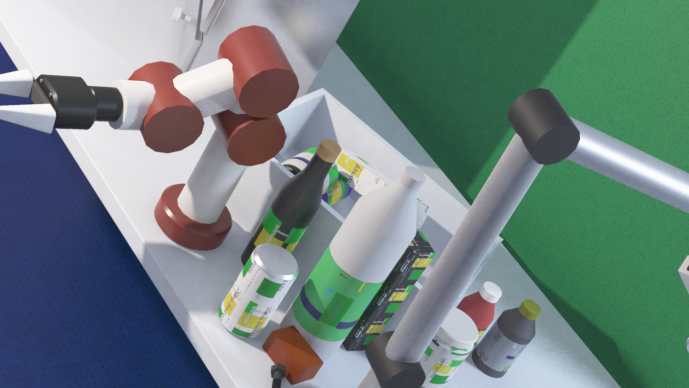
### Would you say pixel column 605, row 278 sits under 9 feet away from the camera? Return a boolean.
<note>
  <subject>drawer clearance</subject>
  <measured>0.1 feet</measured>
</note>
true

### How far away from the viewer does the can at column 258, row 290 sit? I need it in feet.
approx. 5.8 feet

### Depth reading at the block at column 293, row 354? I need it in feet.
approx. 5.9 feet

